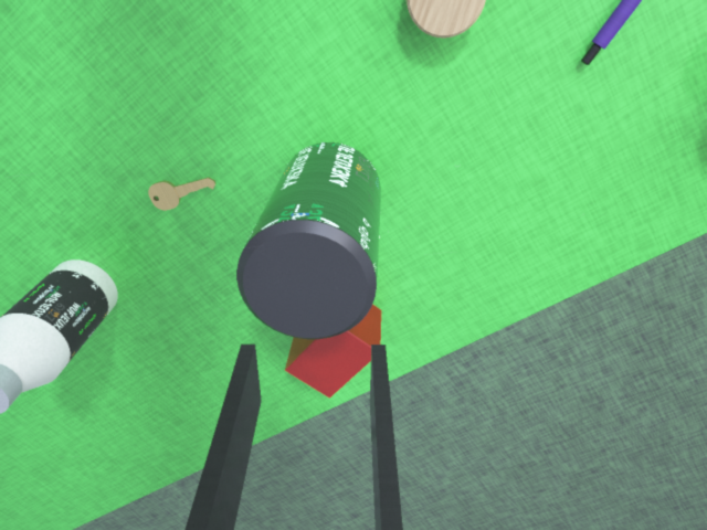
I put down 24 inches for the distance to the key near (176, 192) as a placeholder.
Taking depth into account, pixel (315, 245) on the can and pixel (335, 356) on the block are 6 inches apart.
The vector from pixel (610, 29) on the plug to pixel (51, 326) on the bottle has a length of 15 inches.
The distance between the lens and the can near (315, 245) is 9 inches.
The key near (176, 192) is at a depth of 14 inches.
